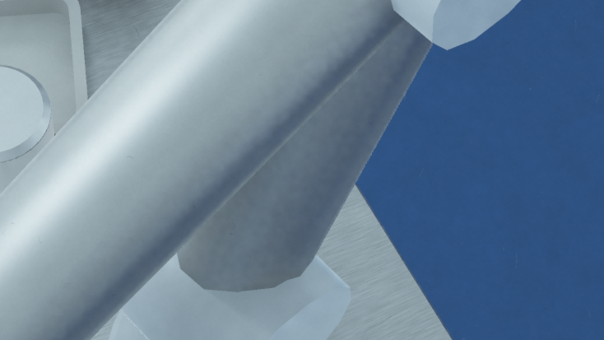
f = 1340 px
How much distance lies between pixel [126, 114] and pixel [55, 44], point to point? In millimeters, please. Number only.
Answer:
398
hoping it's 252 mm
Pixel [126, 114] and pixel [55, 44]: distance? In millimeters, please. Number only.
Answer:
398
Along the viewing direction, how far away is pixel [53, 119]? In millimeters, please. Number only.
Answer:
876
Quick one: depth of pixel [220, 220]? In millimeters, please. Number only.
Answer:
623
